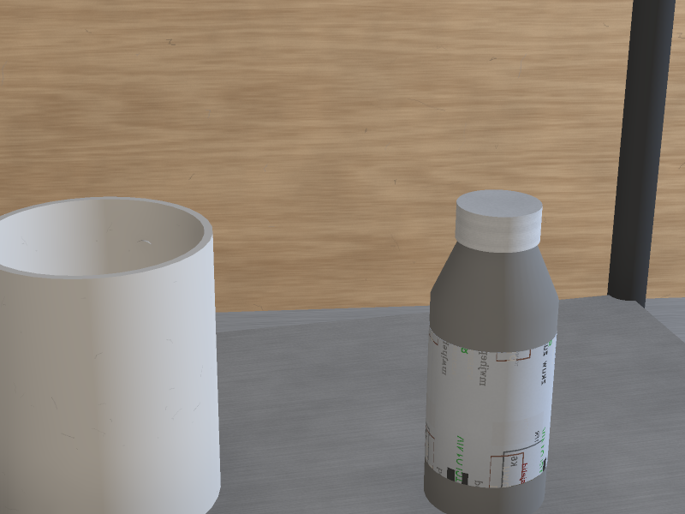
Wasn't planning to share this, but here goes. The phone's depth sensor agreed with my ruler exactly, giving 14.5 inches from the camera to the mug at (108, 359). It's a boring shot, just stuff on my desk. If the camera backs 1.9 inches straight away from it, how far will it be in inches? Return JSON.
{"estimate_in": 16.4}
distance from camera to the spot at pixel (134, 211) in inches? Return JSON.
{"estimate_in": 16.7}
